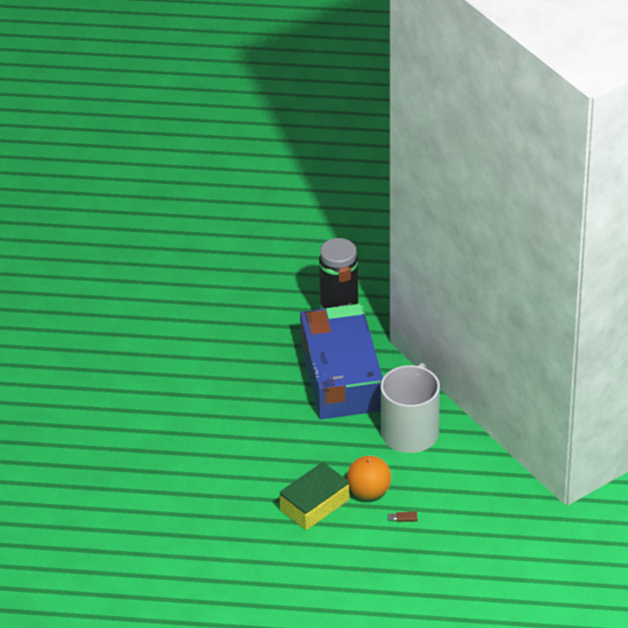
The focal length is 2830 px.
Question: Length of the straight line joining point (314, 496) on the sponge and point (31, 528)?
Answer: ~0.42 metres

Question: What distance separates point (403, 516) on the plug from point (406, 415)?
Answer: approx 0.16 metres

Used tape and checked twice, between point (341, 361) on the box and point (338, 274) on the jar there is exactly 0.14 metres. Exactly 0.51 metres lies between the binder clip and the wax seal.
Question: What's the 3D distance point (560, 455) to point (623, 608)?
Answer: It comes to 0.24 metres.

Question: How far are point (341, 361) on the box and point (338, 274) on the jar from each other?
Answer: 0.14 metres

